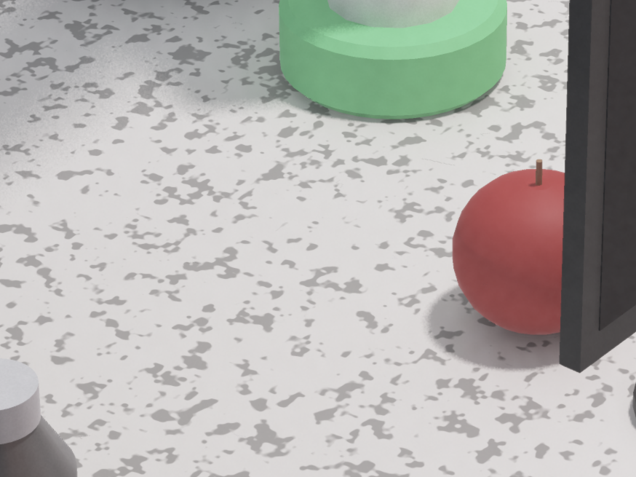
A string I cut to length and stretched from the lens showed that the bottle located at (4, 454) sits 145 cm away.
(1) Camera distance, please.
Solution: The answer is 145 cm.
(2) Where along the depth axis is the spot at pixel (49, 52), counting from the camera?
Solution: 202 cm from the camera.
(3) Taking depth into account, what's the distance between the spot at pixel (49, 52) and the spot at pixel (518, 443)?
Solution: It comes to 48.8 cm.
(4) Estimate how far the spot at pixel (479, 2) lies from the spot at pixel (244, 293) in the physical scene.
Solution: Straight line: 27.7 cm.
